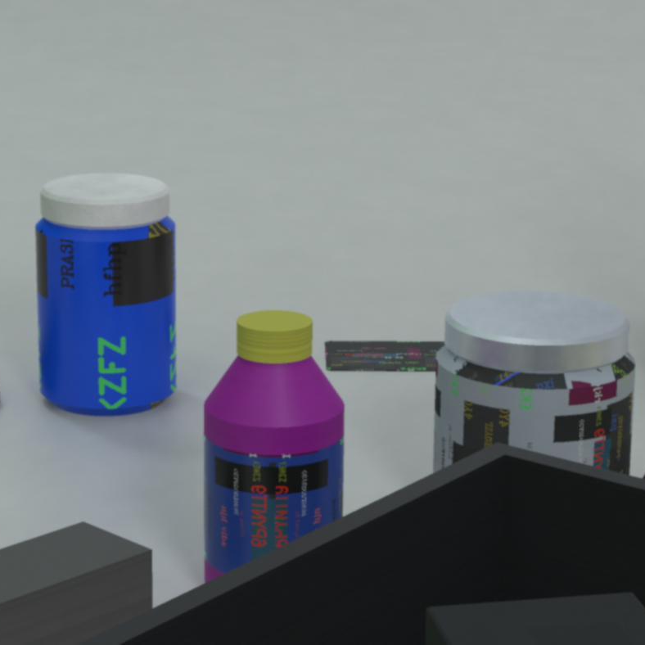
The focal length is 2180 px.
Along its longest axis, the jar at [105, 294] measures 0.123 metres.
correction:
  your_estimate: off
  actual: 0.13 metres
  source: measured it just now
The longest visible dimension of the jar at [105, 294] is 0.13 metres.
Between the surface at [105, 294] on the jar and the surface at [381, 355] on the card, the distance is 0.201 metres.
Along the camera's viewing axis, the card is 1.272 metres out.
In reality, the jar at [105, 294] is 0.073 metres wide.
